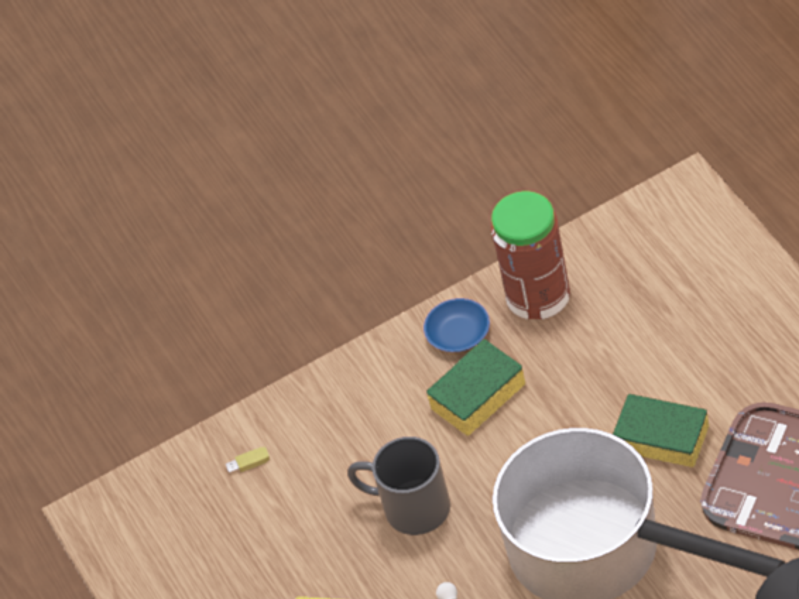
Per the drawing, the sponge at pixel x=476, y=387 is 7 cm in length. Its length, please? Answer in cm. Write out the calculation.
Physical size ≈ 7.0 cm (your figure)
No estimate is needed, so the answer is 7.0 cm.
